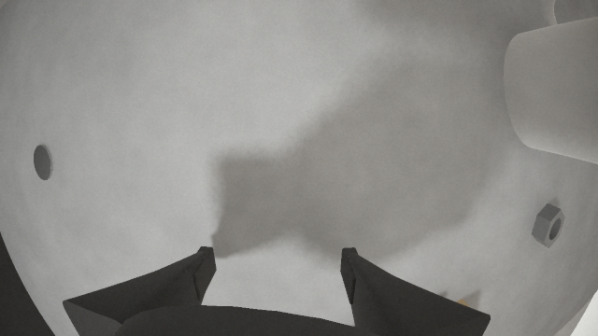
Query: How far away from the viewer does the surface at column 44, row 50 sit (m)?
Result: 0.094 meters
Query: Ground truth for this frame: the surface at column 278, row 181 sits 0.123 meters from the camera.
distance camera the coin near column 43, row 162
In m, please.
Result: 0.109 meters
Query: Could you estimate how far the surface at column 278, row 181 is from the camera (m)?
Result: 0.123 meters
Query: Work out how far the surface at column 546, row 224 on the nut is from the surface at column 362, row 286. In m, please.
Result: 0.187 meters
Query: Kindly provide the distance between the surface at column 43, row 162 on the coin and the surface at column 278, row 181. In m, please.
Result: 0.17 meters
